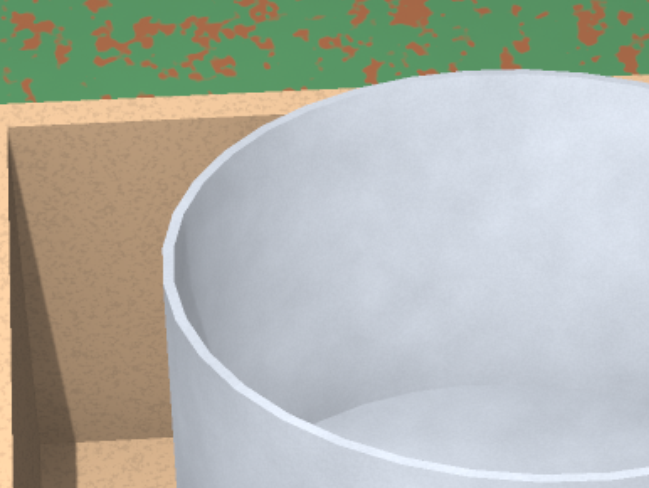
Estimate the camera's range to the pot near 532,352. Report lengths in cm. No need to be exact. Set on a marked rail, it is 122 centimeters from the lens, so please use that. 122 centimeters.
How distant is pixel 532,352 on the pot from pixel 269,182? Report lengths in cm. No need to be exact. 15 centimeters.
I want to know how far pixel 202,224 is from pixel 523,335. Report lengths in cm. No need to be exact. 18 centimeters.
